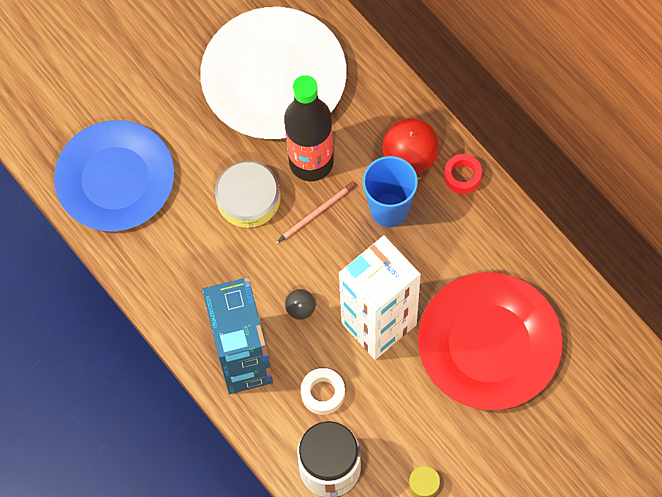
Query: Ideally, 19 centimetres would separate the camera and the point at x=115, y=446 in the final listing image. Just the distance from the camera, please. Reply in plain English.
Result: 297 centimetres from the camera.
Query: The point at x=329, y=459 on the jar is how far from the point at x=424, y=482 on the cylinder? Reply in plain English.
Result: The distance is about 14 centimetres.
